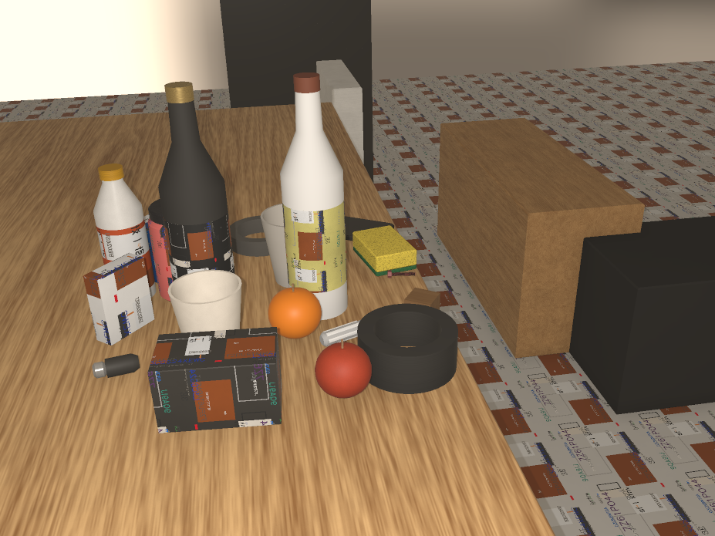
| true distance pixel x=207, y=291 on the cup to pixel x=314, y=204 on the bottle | 16.3 centimetres |
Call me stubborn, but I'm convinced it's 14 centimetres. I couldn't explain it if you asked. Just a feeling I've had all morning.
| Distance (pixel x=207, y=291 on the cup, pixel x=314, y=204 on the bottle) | 16.3 centimetres |
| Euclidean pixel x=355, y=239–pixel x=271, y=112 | 85.8 centimetres |
